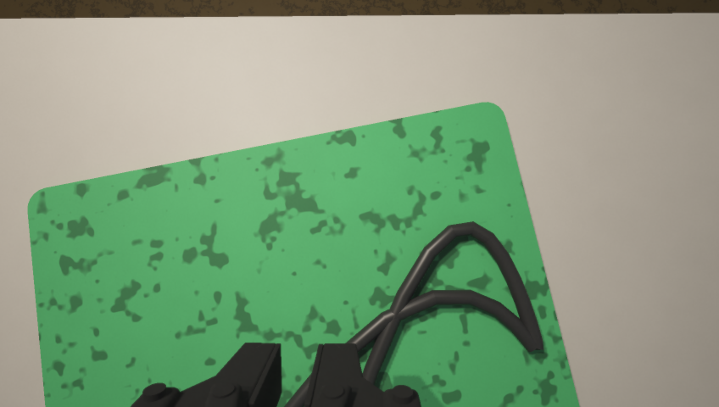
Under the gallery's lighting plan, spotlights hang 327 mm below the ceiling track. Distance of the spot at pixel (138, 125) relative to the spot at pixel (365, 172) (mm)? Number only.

109

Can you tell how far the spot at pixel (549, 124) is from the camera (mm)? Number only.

169

